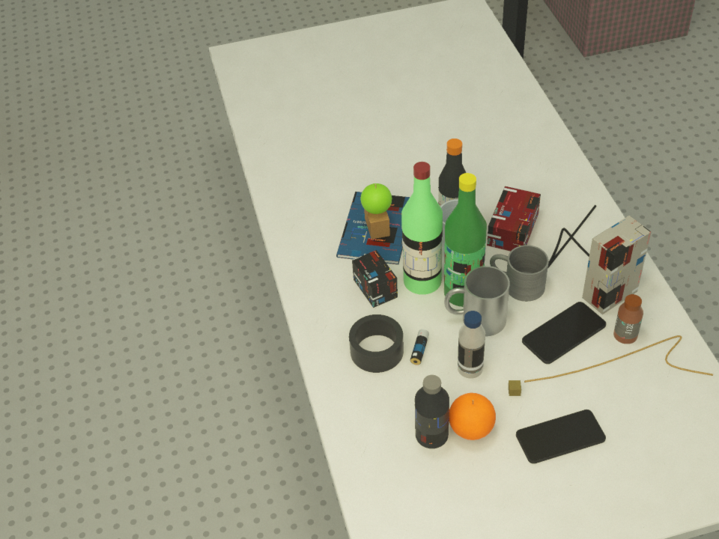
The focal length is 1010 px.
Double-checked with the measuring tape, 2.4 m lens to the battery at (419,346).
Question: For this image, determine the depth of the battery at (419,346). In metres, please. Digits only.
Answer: 2.4

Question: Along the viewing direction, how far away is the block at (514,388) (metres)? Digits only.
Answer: 2.31

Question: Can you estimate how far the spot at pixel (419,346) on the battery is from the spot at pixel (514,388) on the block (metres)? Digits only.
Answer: 0.25

